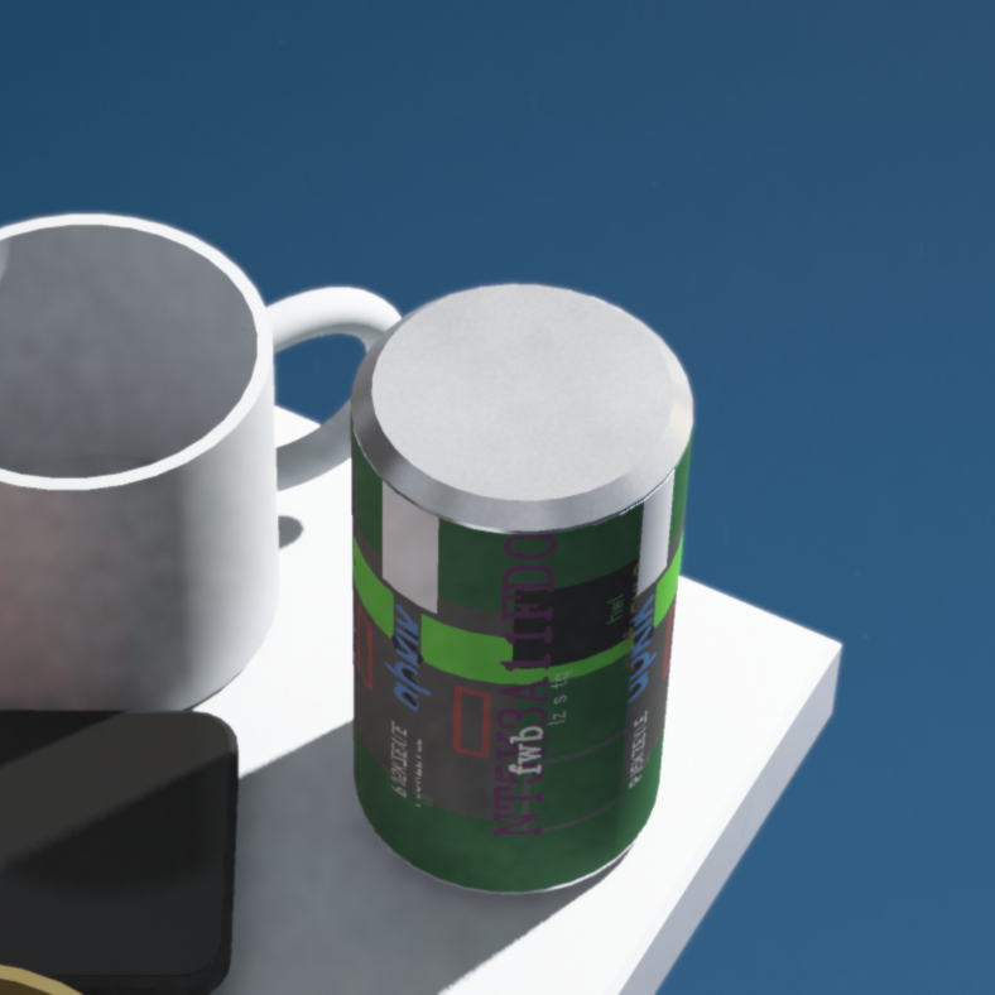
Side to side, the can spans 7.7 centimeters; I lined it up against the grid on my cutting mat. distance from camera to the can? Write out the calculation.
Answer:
Actual span = 7.7 cm (from the question)
Edges: (352, 589), (677, 589)
Span in the image = 677 - 352 = 325 px
Focal length ≈ 3660 px
Depth = focal length × actual span / span in the image = 3660 × 7.7 / 325 = 86.7 cm
